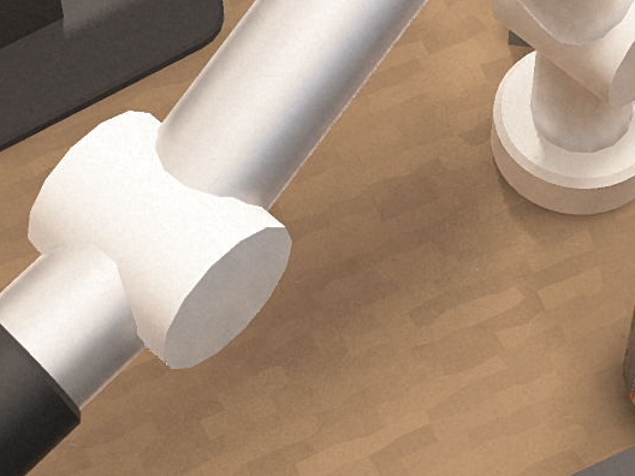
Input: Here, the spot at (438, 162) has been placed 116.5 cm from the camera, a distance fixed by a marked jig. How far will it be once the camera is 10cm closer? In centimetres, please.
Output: 106.5
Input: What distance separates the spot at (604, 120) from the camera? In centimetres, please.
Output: 111
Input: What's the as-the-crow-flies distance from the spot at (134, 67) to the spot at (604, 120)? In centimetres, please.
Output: 23.1
